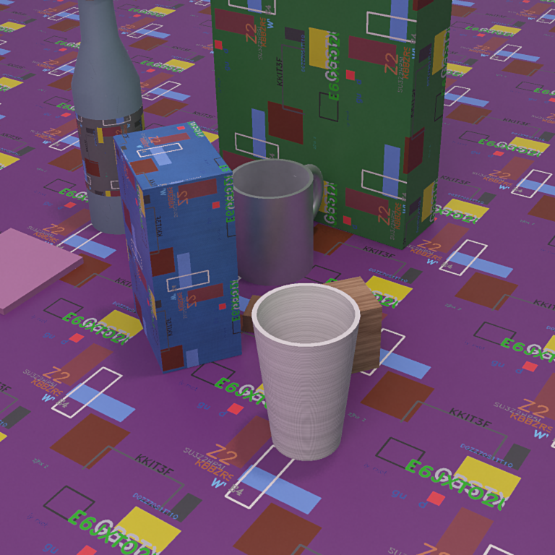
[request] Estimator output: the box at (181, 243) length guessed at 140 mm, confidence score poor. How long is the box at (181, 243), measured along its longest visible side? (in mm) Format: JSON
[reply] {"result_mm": 178}
